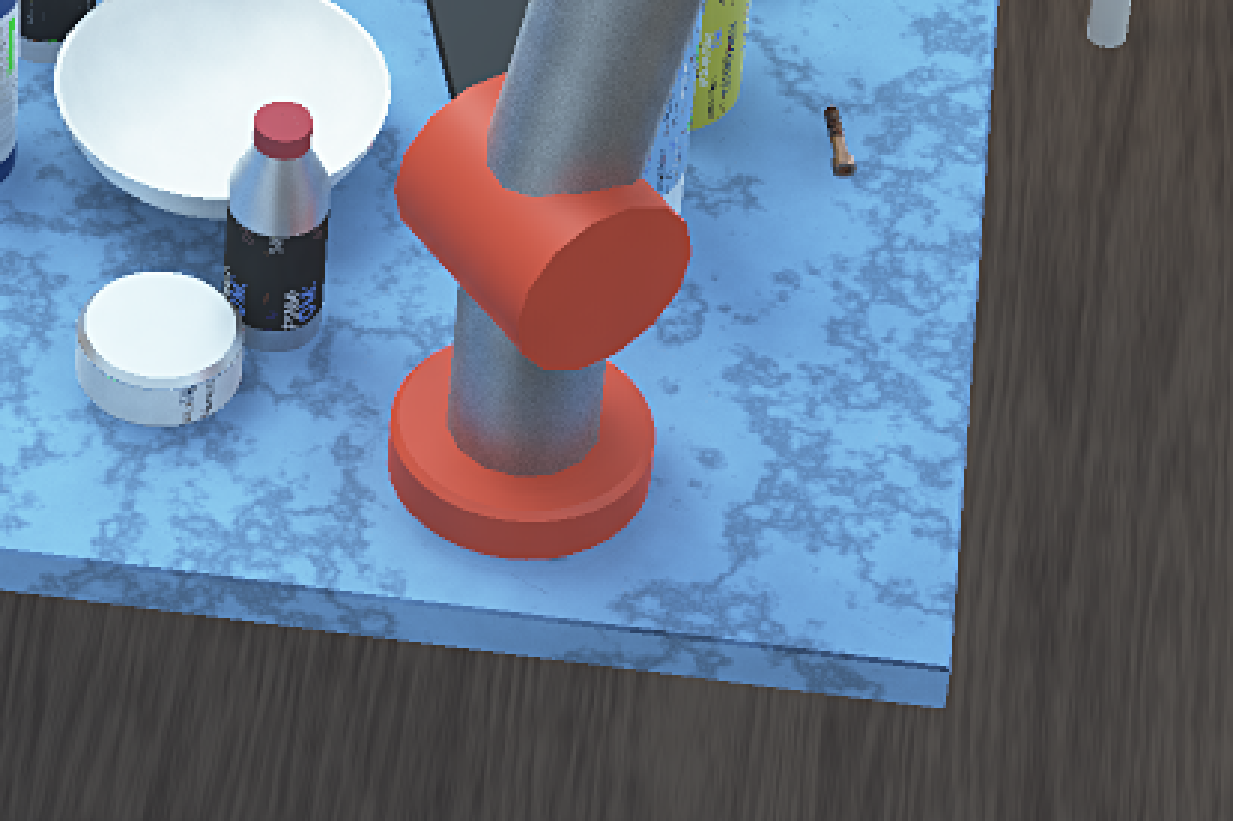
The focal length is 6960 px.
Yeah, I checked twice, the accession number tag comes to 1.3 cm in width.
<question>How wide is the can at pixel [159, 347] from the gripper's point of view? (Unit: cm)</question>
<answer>8 cm, roughly.</answer>
